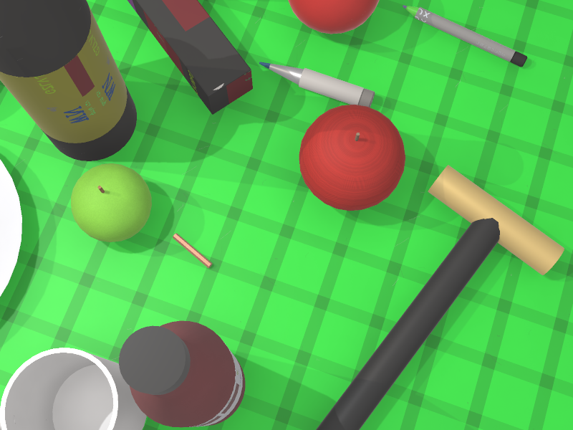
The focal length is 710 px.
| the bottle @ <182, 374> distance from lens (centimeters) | 32 |
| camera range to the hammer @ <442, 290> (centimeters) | 53.7 |
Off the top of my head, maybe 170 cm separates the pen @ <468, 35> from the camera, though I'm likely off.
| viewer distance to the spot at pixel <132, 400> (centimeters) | 48.7 |
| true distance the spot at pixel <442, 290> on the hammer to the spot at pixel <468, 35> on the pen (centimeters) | 22.9 |
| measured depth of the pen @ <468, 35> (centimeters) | 61.5 |
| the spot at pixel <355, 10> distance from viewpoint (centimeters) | 57.3 |
